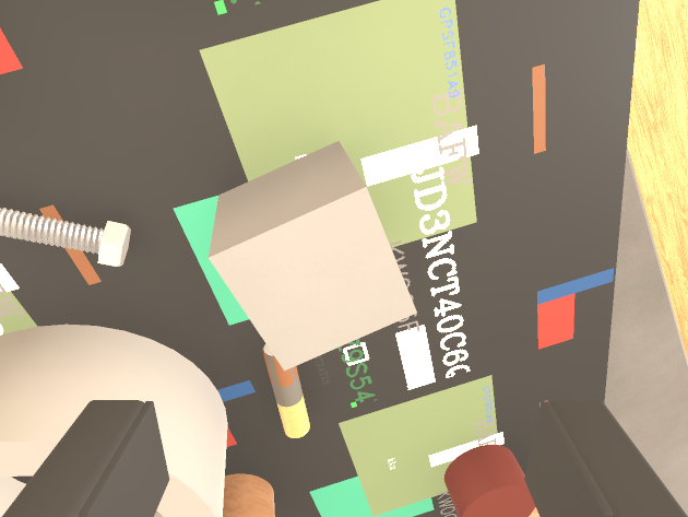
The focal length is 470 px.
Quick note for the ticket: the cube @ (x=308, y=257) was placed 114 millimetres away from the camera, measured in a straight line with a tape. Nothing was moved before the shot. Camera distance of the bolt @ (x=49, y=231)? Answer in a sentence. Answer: The depth is 132 millimetres.
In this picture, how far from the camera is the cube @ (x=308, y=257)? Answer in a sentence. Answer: The depth is 114 millimetres.
